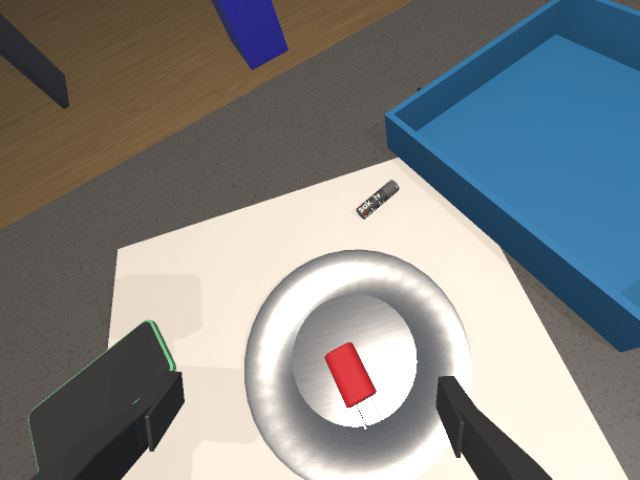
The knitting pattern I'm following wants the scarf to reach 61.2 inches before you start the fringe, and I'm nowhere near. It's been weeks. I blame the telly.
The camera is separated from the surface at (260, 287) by 13.5 inches.
